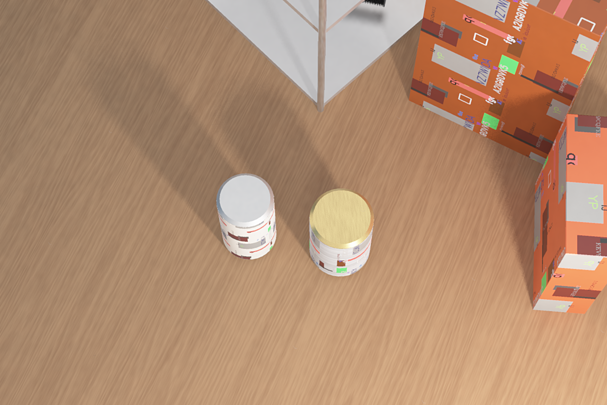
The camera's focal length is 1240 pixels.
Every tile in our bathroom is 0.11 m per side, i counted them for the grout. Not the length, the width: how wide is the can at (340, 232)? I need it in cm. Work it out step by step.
Distance ~ 142.0 cm
Edges: (310, 231), (372, 233)
Size in pixels = sqrt((372 - 310)**2 + (233 - 231)**2) = 62 px
Real size = distance * size in pixels / focal length = 142.0 * 62 / 1240 = 7.1 cm
